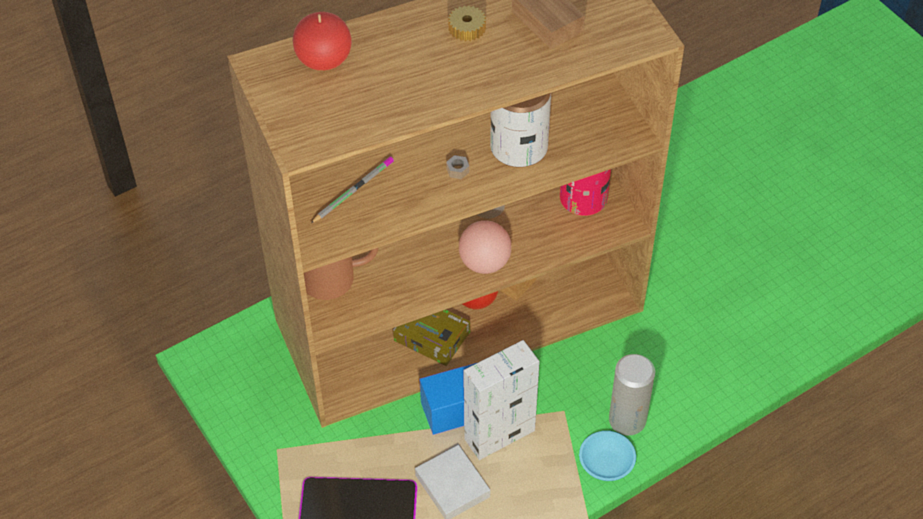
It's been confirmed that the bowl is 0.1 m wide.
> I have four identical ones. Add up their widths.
Going by the figure you gave, it's 0.4 m.
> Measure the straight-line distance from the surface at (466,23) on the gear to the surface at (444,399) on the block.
I get 0.72 m.
